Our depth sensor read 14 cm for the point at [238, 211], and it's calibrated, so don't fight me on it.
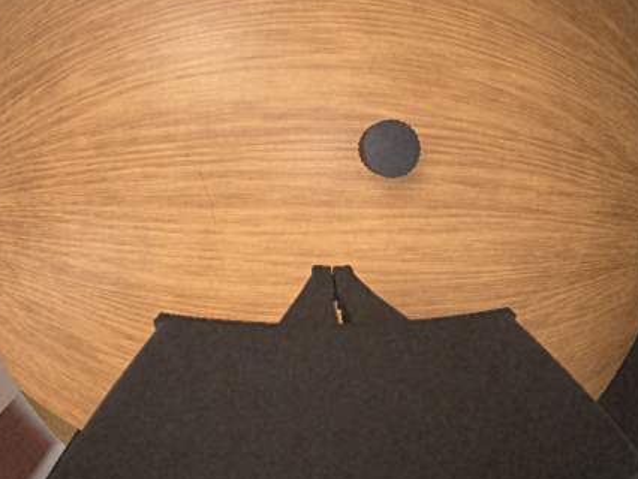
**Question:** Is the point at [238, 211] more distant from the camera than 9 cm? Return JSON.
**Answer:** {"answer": true}

